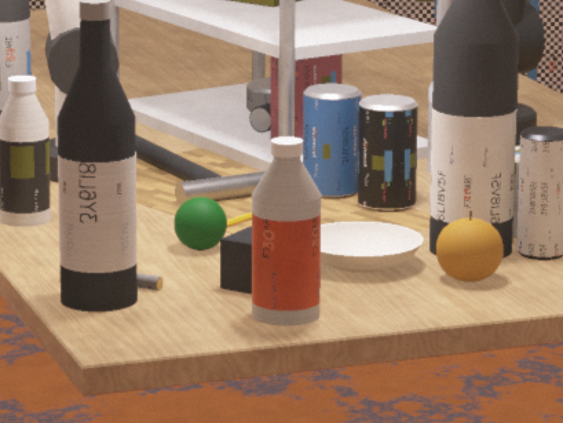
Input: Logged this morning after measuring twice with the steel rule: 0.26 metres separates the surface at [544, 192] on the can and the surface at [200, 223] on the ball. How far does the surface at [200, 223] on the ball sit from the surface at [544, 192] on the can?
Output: 0.26 metres
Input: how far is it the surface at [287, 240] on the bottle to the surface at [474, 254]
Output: 0.17 metres
